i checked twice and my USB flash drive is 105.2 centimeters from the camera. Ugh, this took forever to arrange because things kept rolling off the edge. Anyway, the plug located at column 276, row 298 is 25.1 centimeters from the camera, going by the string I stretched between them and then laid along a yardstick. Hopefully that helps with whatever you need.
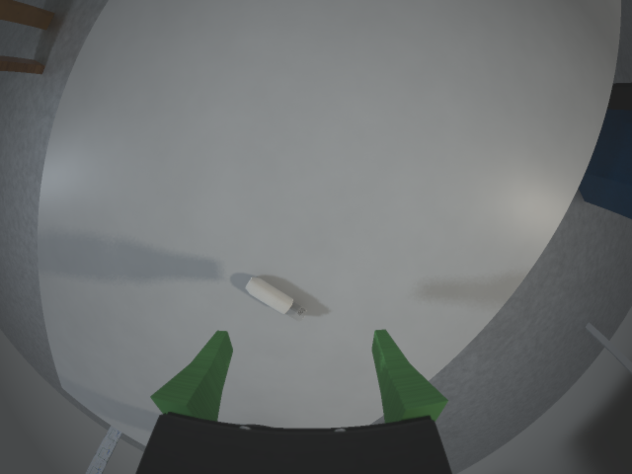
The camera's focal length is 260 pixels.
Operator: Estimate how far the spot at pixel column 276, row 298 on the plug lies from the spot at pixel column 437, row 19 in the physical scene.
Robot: 33.3 centimeters.
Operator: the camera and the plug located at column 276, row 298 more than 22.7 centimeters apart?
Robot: Yep.
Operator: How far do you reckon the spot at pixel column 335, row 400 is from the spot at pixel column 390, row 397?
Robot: 26.3 centimeters.
